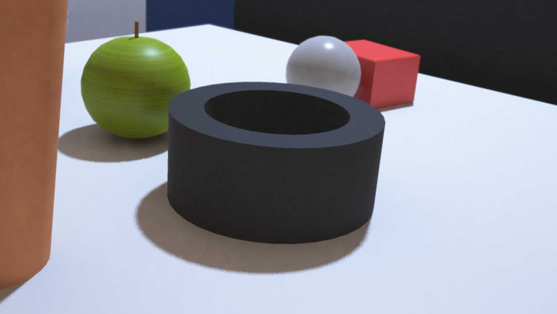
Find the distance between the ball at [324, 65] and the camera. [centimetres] The depth at the ball at [324, 65] is 48.7 centimetres.
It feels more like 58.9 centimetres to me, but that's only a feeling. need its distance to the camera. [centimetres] In camera coordinates, the ball at [324, 65] has a depth of 48.7 centimetres.
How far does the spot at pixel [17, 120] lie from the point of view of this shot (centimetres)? The spot at pixel [17, 120] has a depth from the camera of 24.4 centimetres.
